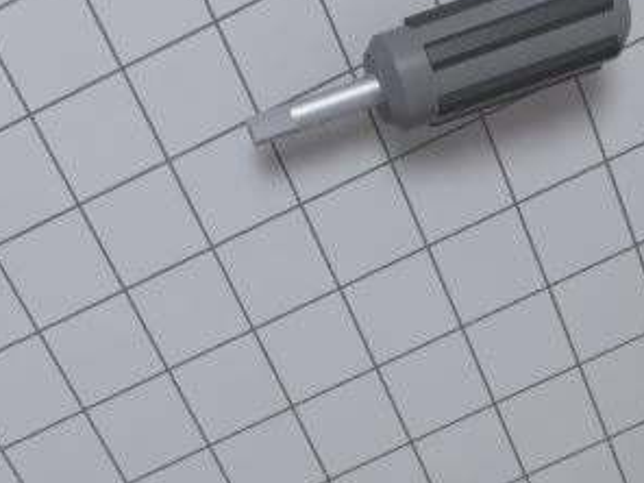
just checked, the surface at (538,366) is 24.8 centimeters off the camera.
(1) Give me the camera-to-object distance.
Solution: 24.8 centimeters
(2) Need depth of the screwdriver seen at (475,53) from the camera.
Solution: 19.7 centimeters
